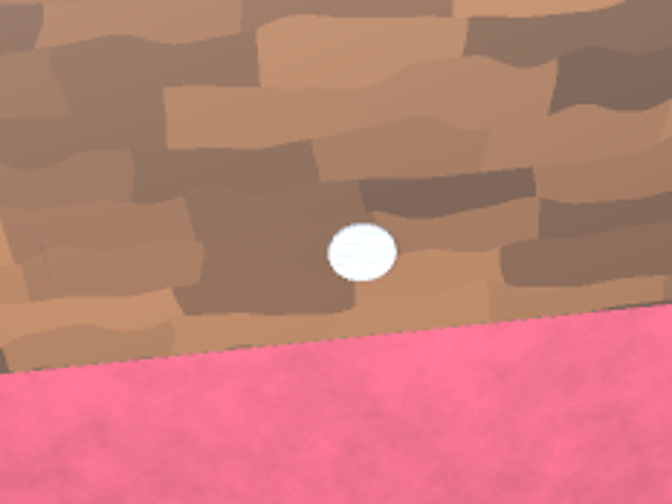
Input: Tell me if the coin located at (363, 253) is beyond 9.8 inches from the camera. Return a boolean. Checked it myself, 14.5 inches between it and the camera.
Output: True
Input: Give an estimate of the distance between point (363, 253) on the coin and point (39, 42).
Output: Around 5 inches.
